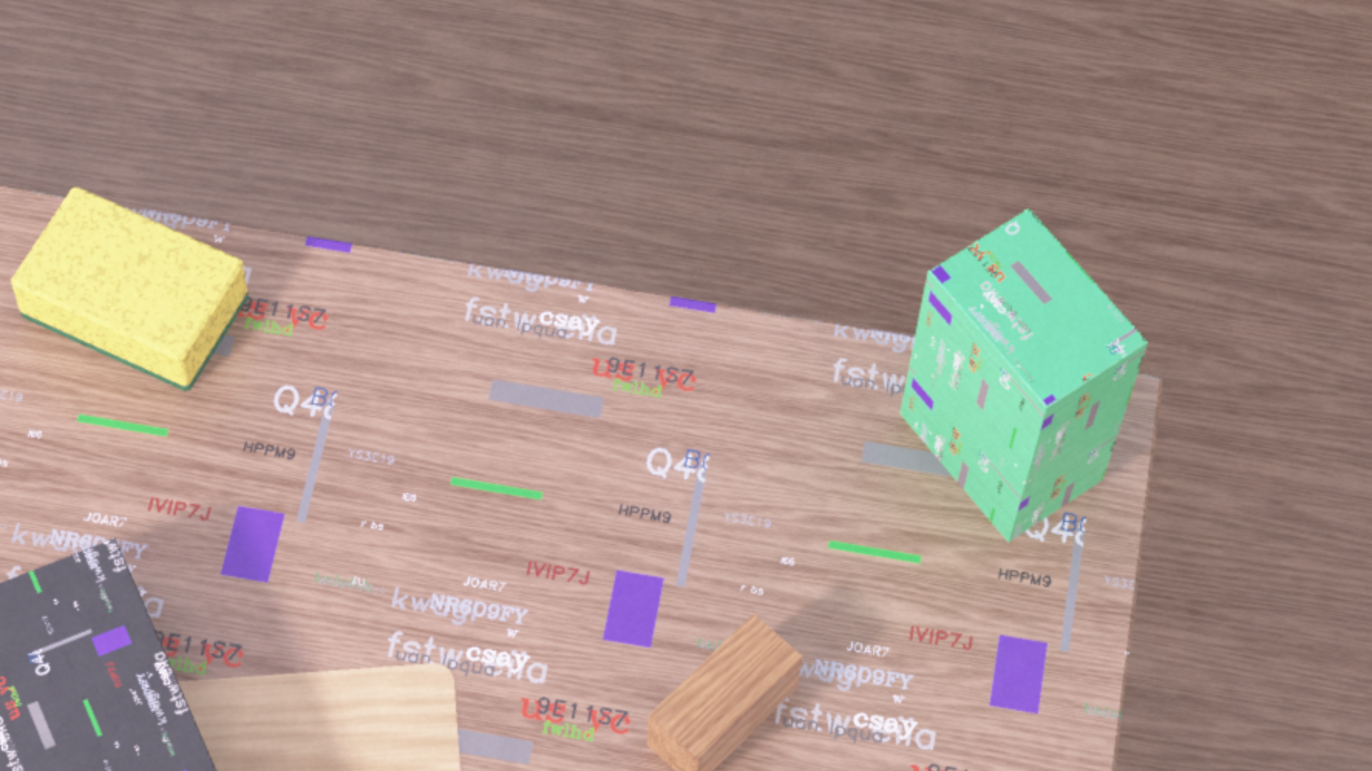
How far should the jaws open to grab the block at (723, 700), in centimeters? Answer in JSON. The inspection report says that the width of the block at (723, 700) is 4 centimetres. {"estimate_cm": 4}
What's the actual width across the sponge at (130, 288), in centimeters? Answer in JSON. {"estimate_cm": 7}
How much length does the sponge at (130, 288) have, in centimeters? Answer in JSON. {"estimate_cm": 11}
